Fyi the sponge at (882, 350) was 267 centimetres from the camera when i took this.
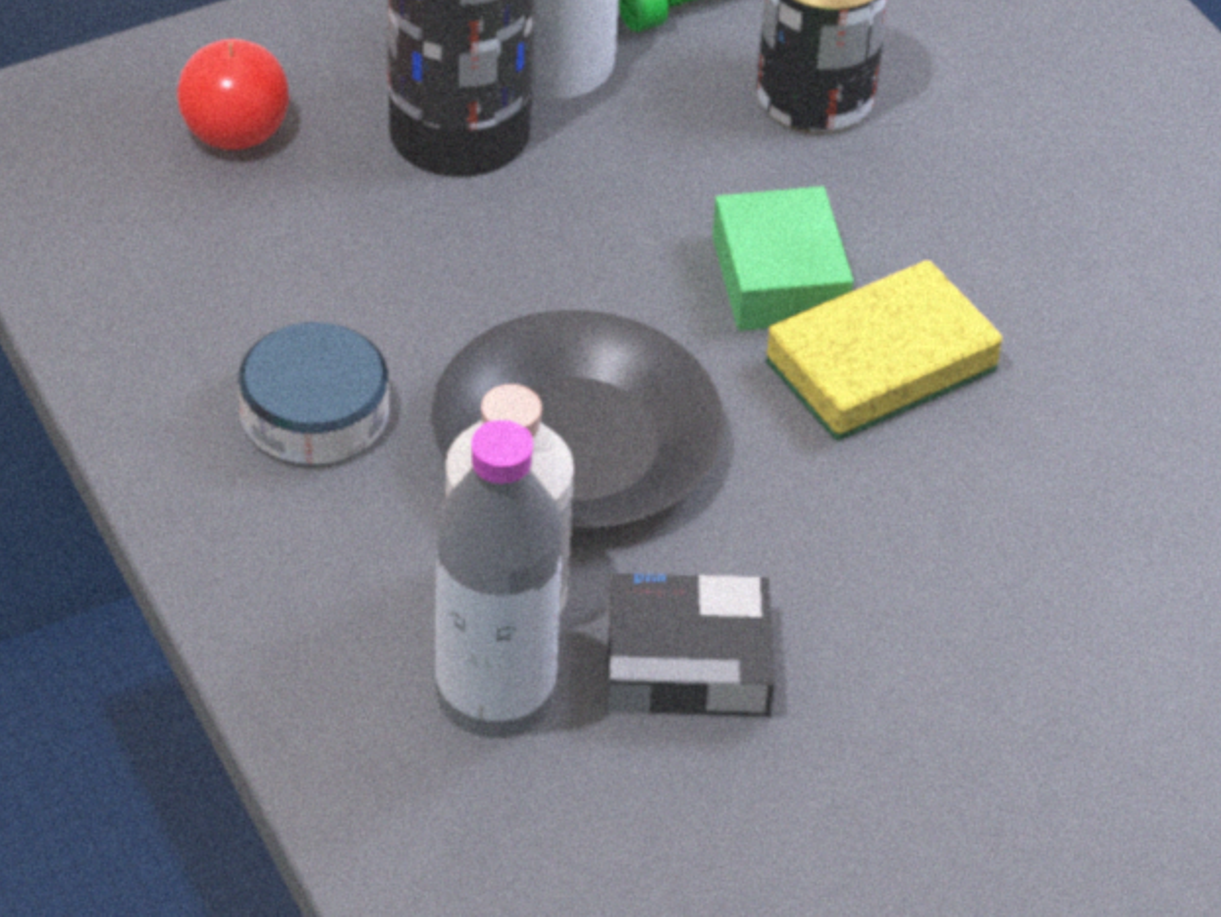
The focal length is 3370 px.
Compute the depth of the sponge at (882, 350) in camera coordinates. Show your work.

Distance from the camera: about 267.0 cm (your figure)
Answer: 267.0 cm
